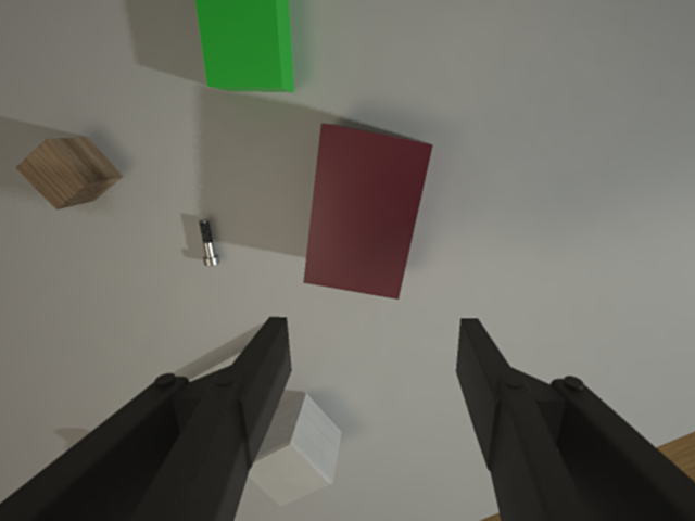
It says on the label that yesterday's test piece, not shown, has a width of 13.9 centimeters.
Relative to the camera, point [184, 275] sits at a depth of 24 centimeters.
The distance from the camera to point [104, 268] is 24.5 centimeters.
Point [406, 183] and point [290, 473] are 19.8 centimeters apart.
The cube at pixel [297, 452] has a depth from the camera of 22.4 centimeters.
